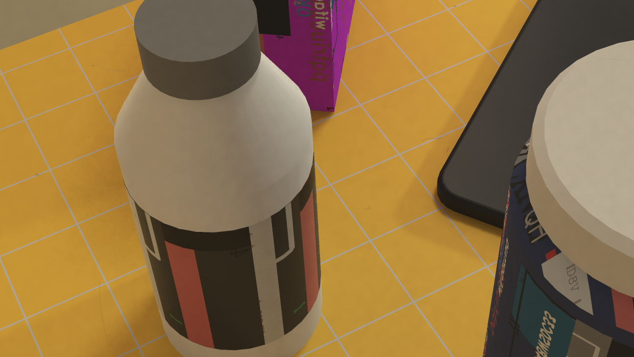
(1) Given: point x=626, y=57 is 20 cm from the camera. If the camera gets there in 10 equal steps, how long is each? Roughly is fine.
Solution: Going by the figure you gave, it's 2 cm.
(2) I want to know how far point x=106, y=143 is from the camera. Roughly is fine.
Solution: The camera is 38 cm from point x=106, y=143.
